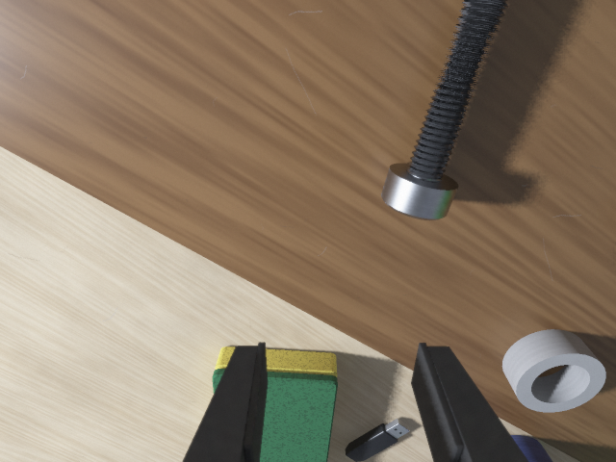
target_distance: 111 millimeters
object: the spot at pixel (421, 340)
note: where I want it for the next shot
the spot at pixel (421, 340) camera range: 231 millimeters.
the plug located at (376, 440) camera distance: 267 millimeters.
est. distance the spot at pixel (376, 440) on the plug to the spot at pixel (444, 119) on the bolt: 224 millimeters.
